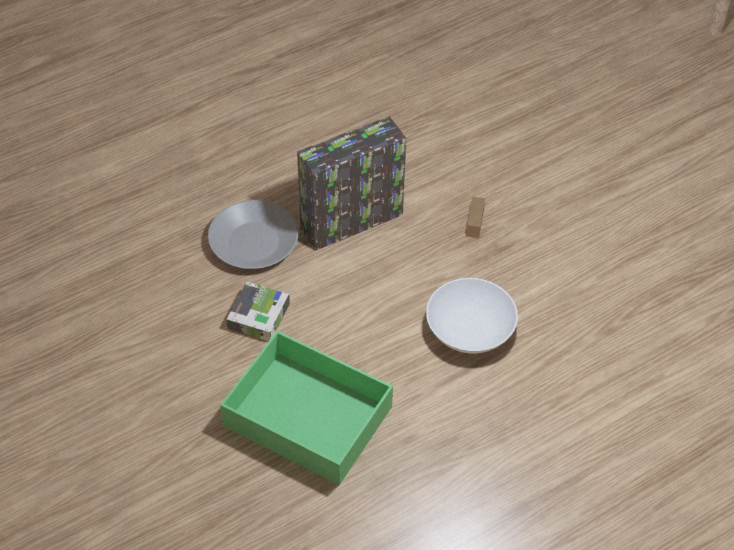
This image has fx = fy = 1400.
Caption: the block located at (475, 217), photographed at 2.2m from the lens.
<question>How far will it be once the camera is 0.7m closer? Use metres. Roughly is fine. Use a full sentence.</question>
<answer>Going by the figure you gave, it's 1.5m.</answer>
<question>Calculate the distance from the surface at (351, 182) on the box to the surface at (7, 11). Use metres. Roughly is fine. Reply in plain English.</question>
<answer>Straight-line distance, the surface at (351, 182) on the box to the surface at (7, 11): 0.8m.</answer>
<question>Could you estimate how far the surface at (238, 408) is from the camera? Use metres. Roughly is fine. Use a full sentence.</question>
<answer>The distance between the lens and the surface at (238, 408) is 2m.</answer>
